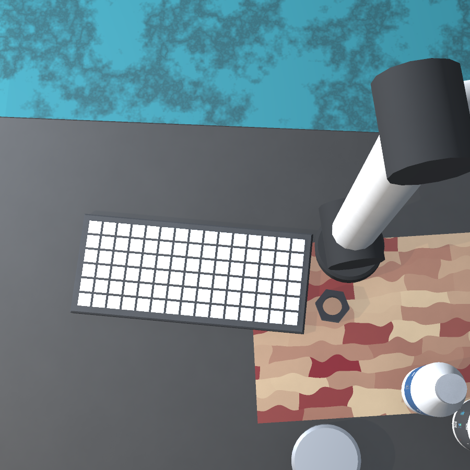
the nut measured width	0.038 meters
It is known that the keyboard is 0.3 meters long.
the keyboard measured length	0.3 meters
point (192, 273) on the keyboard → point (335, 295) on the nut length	0.185 meters
